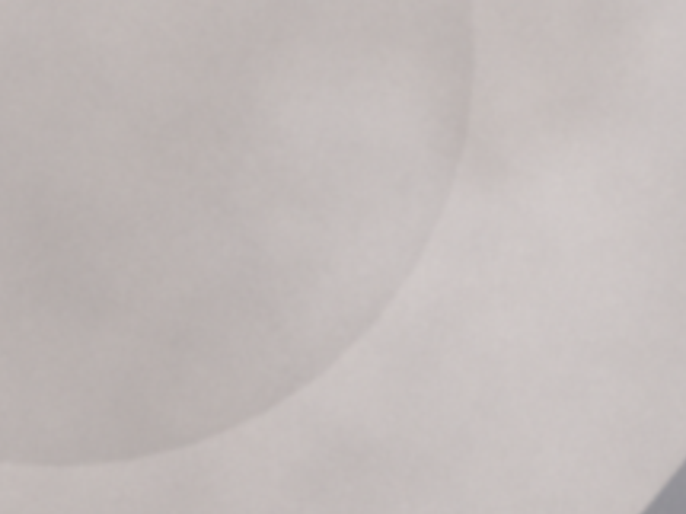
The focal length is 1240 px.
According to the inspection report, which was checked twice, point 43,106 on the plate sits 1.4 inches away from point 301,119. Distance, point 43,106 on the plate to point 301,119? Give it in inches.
1.4

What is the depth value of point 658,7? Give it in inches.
6.3

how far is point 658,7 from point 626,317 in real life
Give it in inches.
1.7

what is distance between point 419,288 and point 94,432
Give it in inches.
2.1

